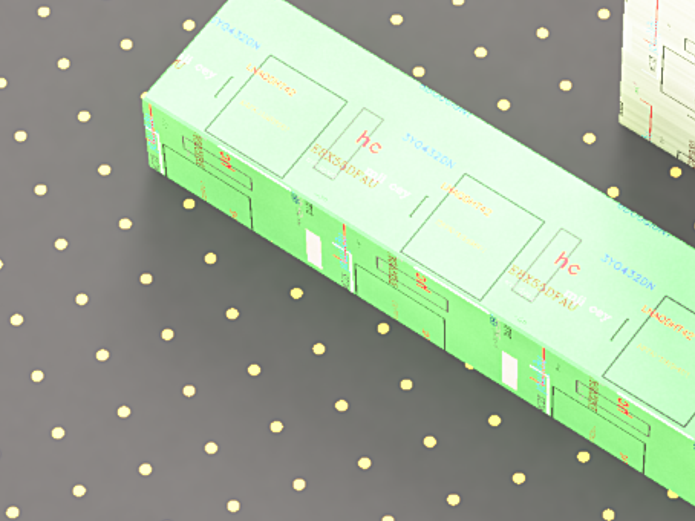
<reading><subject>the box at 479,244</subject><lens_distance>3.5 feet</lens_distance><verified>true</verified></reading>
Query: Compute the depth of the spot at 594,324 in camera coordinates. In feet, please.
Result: It's 3.5 feet away.
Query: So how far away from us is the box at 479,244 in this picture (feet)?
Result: 3.5 feet.
